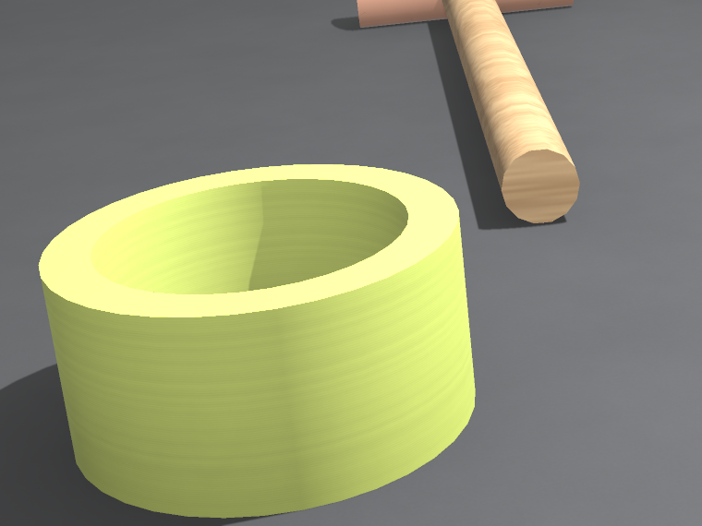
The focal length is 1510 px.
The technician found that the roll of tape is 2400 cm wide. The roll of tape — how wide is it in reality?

Roughly 9.4 cm. The 2400 cm figure must have the wrong number or unit.

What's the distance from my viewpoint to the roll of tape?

31.8 cm

